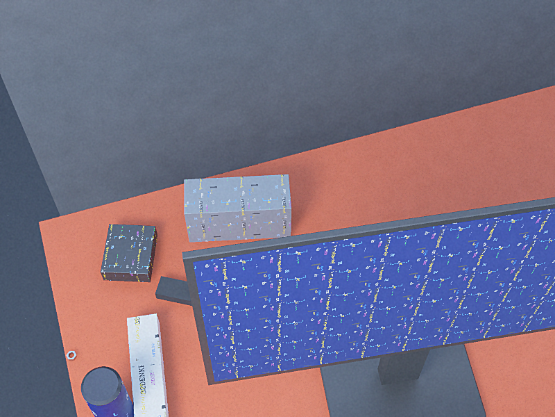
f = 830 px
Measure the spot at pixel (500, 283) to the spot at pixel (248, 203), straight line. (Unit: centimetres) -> Approx. 45.5 centimetres.
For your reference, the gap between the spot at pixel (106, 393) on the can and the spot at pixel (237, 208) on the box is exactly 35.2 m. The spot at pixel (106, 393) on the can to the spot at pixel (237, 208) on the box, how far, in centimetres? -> 35.2 m can't be right. It looks like about 35.2 centimetres.
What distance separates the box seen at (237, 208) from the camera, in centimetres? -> Approx. 126.8 centimetres.
